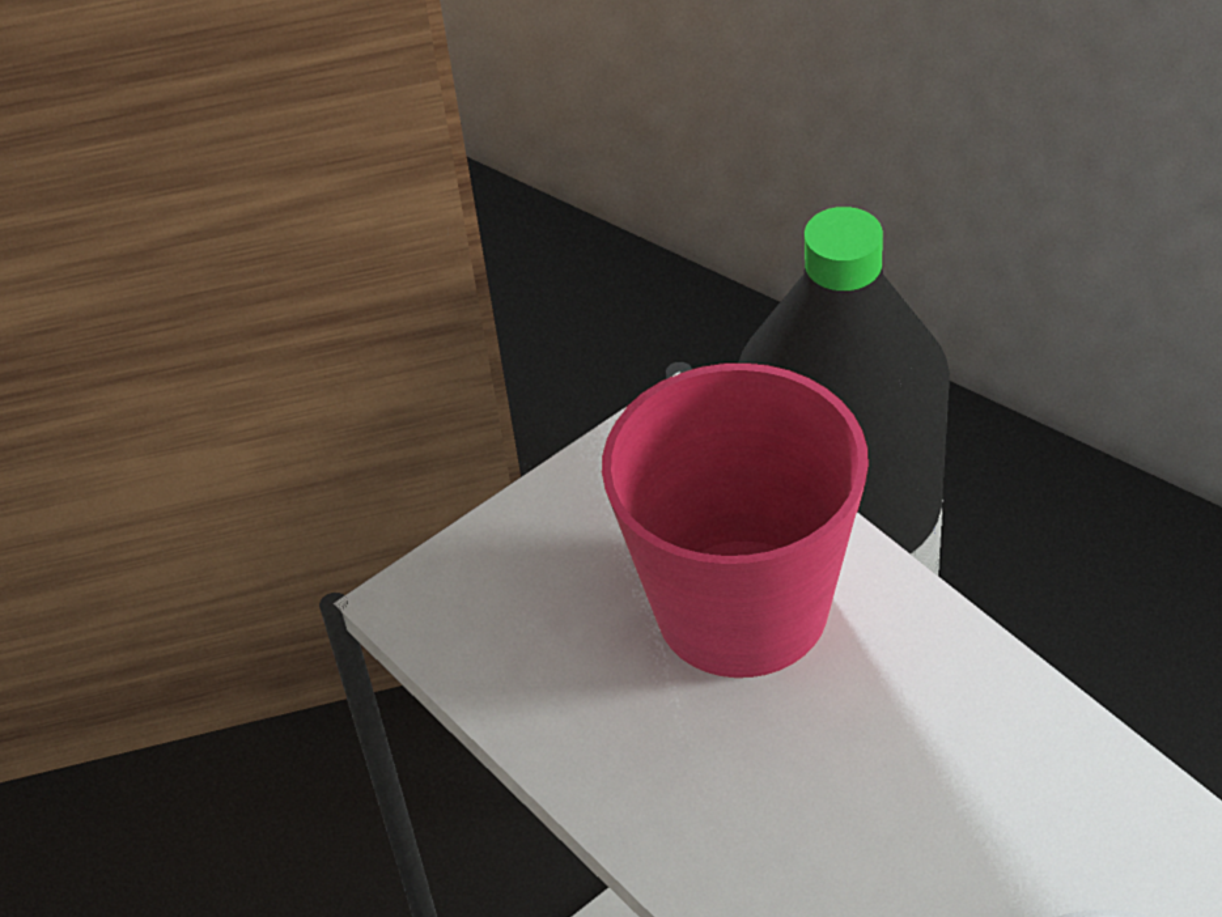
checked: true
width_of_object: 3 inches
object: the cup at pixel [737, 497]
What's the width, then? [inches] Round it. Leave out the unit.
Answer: 3
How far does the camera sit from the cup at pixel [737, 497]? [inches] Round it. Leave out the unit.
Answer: 29
